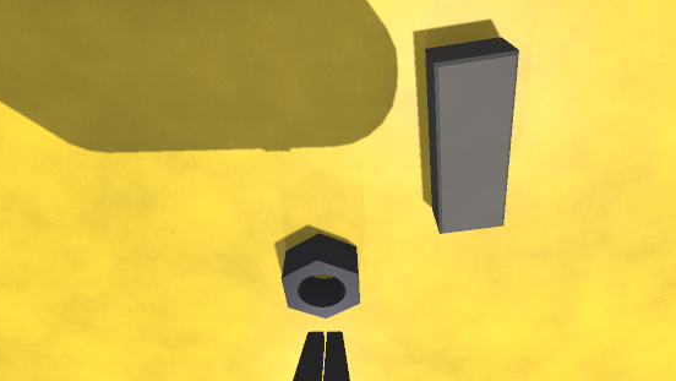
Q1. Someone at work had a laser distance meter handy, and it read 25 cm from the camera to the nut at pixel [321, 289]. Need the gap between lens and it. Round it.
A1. 25 cm

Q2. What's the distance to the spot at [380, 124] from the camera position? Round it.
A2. 20 cm

